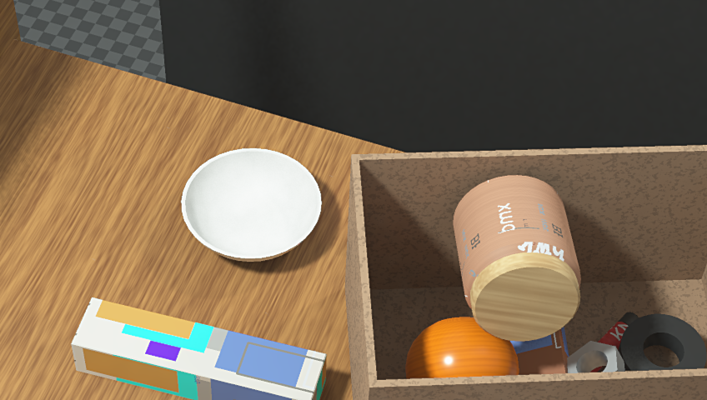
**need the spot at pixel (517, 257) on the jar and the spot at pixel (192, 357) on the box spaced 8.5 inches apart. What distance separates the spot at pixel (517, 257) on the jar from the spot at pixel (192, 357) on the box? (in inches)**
The distance is about 10.6 inches.

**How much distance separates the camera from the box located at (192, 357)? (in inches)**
It's about 48.8 inches away.

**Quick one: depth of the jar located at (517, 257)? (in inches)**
Maybe 45 inches.

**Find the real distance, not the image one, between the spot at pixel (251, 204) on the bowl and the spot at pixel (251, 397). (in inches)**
roughly 8 inches

